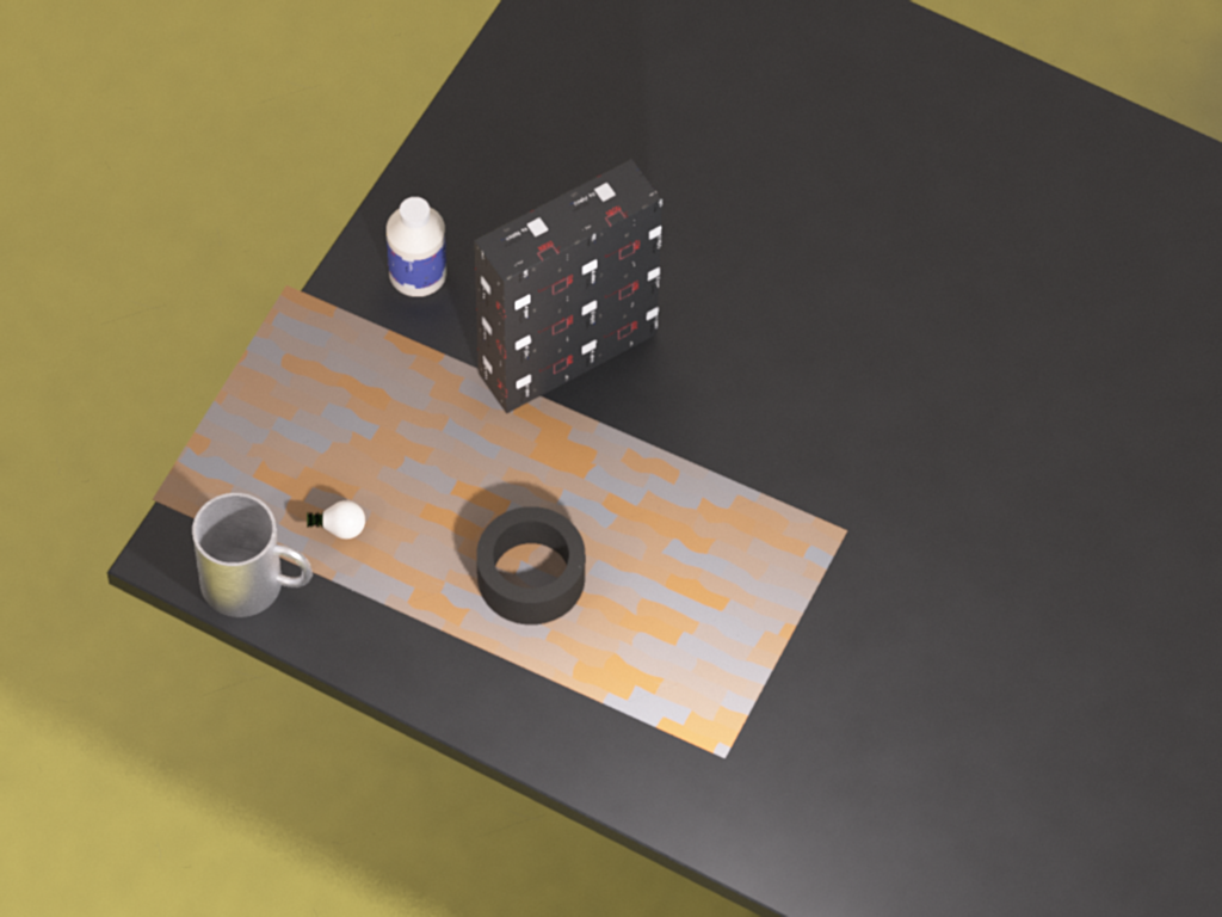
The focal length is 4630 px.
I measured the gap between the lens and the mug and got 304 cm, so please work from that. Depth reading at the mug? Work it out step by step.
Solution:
Distance from the camera = 304.0 cm (given)
So the depth is 304.0 cm.
